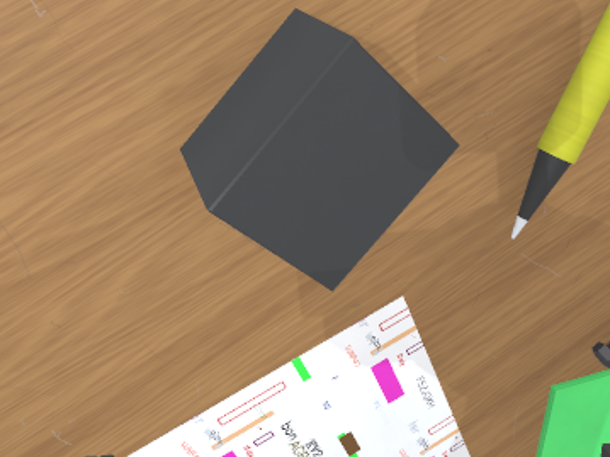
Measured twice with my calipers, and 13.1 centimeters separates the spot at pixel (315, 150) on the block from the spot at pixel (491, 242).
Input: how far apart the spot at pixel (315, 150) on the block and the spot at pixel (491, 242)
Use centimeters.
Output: 13.1 centimeters
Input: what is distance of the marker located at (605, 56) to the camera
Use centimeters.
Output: 23 centimeters
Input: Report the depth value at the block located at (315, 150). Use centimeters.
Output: 17.1 centimeters
